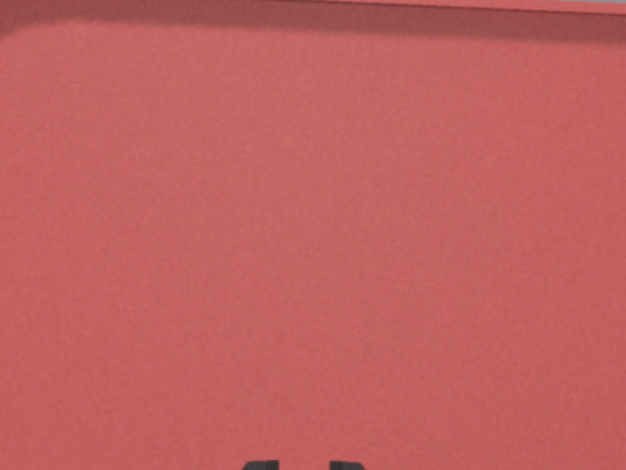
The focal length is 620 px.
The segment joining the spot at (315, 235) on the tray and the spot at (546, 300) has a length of 0.072 m.
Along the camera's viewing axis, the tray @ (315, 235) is 0.178 m out.
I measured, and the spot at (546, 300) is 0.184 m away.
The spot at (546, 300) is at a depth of 0.184 m.
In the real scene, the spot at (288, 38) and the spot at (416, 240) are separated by 0.066 m, point to point.
